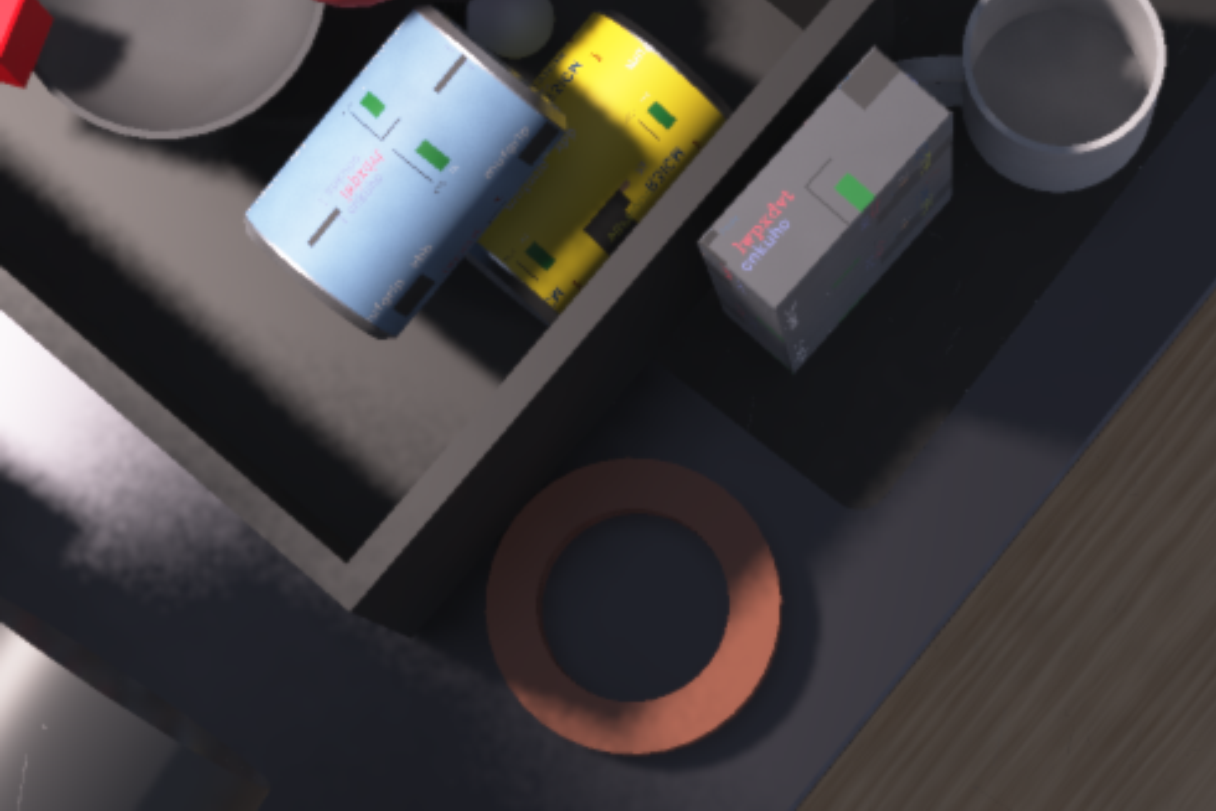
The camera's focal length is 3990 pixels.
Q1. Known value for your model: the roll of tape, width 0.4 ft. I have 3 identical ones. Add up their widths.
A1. 1.2 ft.

